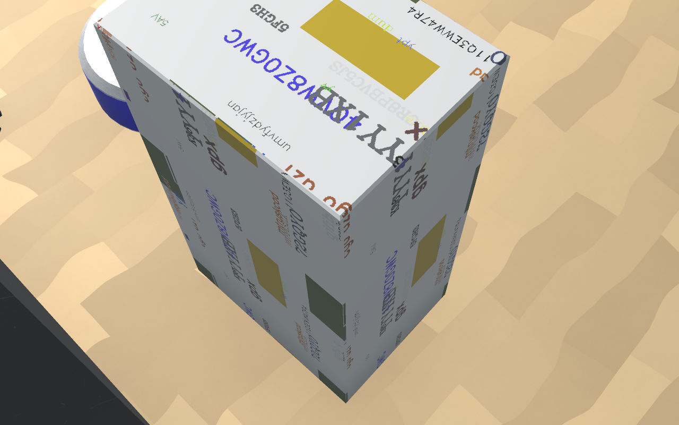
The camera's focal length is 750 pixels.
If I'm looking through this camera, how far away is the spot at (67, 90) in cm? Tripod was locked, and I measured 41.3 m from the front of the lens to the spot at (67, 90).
Roughly 41.3 centimetres. The 41.3 m figure must have the wrong number or unit.
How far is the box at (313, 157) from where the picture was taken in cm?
roughly 18.8 centimetres
